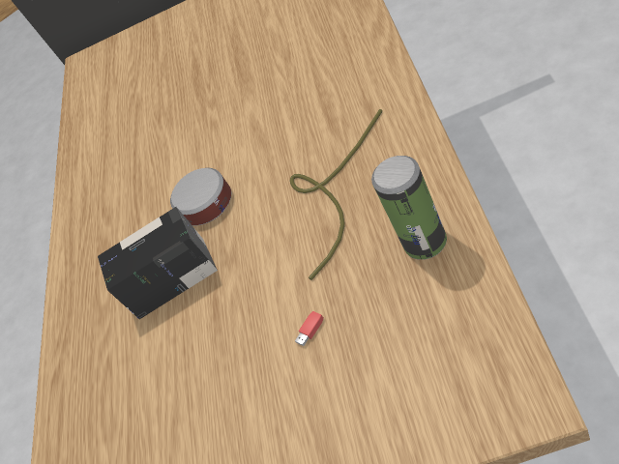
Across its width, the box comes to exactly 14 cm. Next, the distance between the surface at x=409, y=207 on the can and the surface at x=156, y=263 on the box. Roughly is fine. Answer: 35 cm
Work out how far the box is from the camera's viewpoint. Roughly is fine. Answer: 94 cm
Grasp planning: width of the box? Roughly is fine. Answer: 14 cm
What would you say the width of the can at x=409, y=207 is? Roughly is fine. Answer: 5 cm
